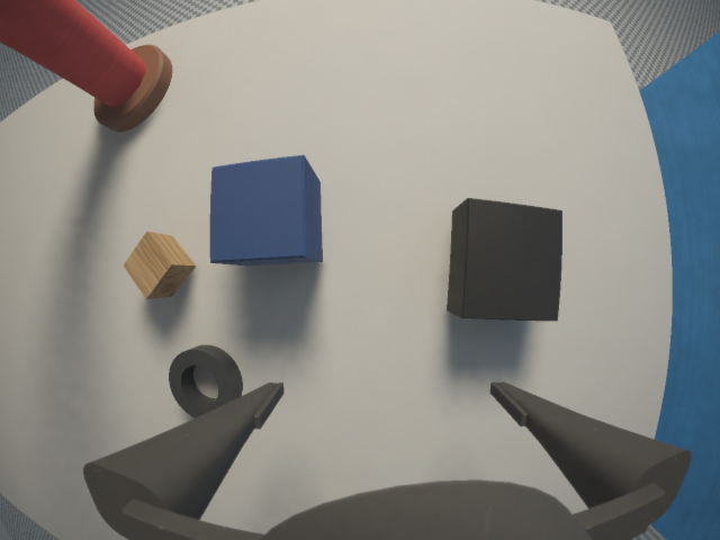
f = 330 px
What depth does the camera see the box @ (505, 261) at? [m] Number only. 0.173
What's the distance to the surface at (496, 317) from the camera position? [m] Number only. 0.173
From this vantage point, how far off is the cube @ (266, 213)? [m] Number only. 0.166
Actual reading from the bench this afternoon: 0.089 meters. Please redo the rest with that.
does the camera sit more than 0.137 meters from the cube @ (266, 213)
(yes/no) no
